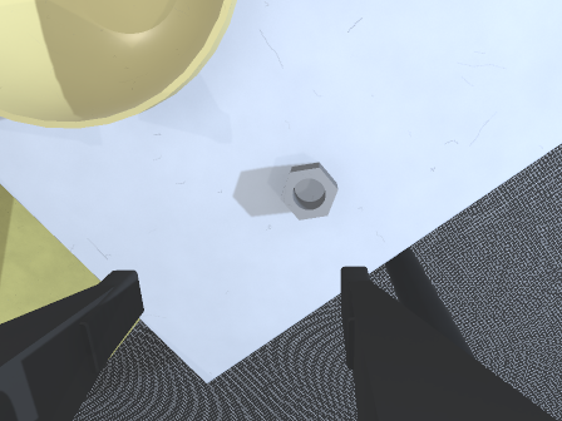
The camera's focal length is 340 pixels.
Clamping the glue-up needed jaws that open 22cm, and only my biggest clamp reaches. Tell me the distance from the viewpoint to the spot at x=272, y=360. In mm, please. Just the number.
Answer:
1233
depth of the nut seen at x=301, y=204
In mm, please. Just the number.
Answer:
226
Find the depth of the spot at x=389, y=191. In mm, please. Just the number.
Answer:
227
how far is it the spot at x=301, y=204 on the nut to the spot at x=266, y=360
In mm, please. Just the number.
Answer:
1129
